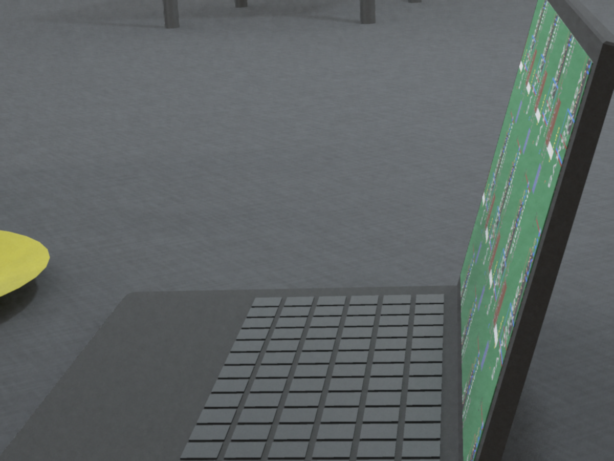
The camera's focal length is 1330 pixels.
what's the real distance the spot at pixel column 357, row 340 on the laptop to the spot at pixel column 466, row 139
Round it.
62 cm
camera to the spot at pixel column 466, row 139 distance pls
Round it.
129 cm
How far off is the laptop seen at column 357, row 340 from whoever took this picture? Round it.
70 cm
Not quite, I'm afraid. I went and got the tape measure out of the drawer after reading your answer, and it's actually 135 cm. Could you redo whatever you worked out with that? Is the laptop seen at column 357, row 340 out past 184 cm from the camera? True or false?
false
